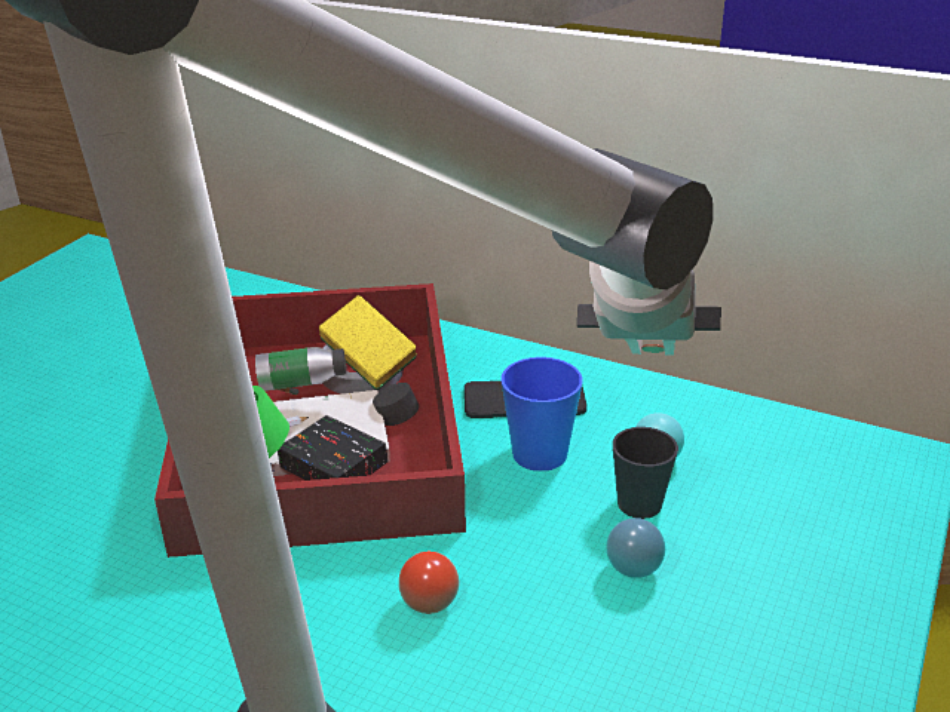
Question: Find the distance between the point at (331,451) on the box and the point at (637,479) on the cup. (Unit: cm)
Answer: The segment joining the point at (331,451) on the box and the point at (637,479) on the cup has a length of 32.1 centimetres.

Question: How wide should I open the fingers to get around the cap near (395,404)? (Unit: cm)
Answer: In reality, the cap near (395,404) is 4.4 centimetres wide.

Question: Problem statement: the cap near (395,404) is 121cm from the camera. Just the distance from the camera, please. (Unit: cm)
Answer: The depth of the cap near (395,404) is 121 centimetres.

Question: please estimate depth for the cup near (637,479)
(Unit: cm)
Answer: The camera sees the cup near (637,479) at a depth of 106.3 centimetres.

